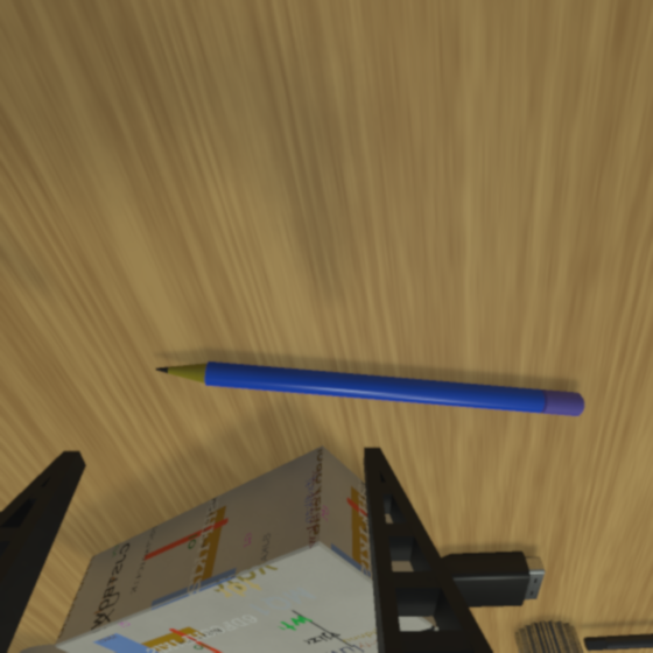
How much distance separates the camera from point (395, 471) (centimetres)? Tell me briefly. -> Around 19 centimeters.
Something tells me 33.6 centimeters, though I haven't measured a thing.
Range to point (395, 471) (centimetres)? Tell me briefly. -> Looks like 19 centimeters.
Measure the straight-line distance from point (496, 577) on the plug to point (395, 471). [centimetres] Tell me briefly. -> roughly 7.5 centimeters
